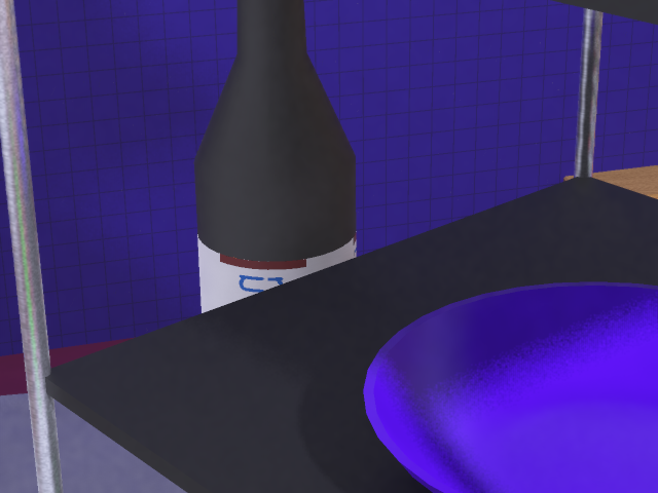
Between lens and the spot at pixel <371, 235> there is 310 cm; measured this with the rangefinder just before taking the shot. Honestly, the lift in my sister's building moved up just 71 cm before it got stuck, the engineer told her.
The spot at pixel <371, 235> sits 310 cm from the camera.
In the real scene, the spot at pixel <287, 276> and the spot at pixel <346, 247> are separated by 3.4 cm, point to point.
